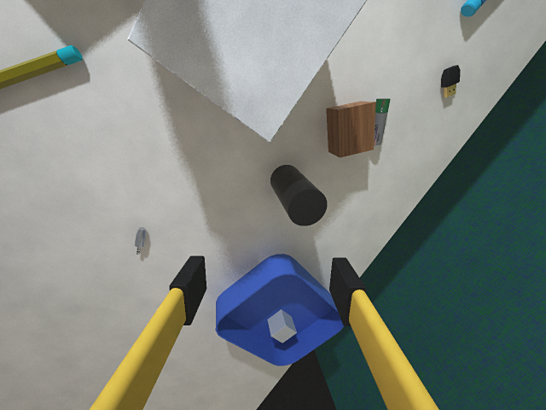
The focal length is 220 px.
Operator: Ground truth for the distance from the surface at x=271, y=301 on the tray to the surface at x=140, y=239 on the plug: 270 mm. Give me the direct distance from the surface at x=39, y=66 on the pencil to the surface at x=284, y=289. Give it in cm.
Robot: 45.4 centimeters
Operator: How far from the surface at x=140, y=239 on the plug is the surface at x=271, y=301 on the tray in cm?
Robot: 27 centimeters
